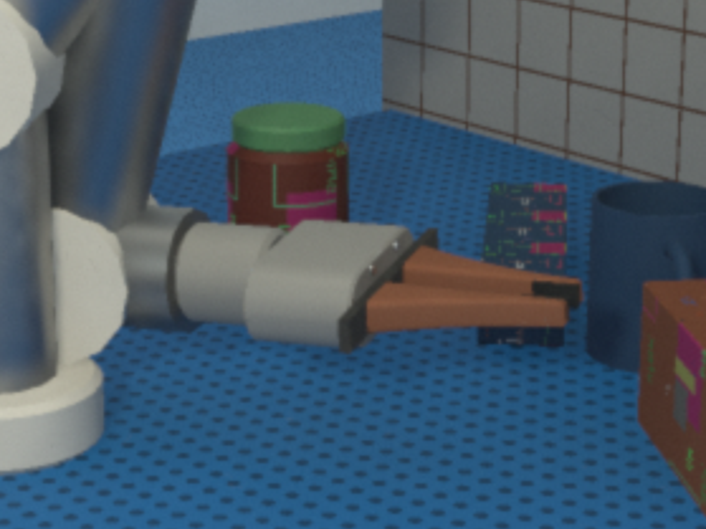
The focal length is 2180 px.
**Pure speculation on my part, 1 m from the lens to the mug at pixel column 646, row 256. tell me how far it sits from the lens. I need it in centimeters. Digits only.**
117.6

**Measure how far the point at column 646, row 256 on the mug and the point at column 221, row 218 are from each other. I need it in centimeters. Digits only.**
37.9

